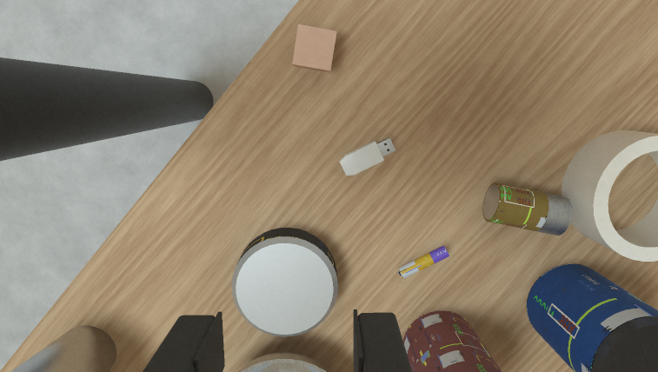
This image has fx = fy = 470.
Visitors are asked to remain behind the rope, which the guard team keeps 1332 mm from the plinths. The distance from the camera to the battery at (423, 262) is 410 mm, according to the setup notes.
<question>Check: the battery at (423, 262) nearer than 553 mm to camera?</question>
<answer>Yep.</answer>
